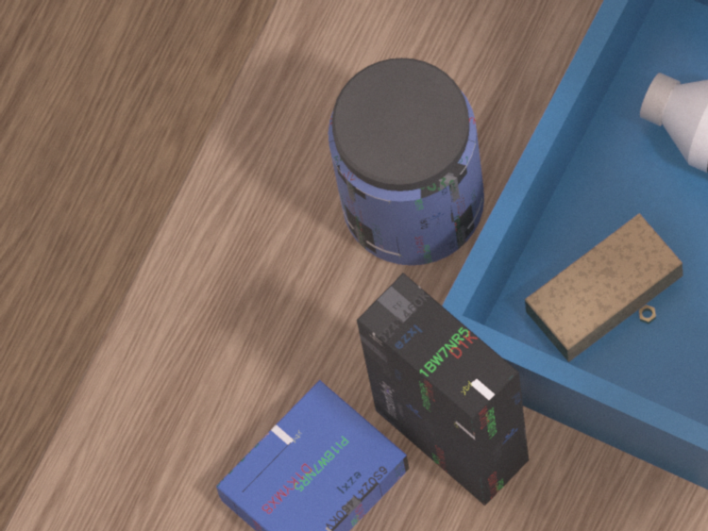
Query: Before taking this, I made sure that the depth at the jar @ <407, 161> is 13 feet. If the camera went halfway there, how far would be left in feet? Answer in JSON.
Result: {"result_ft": 6.5}
